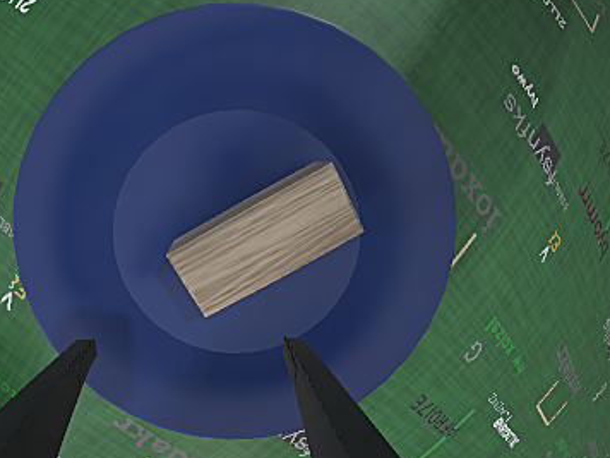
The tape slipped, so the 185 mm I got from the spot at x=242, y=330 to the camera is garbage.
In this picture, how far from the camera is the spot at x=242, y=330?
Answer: Approximately 166 mm.
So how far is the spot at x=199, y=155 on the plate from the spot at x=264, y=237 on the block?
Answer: ~48 mm
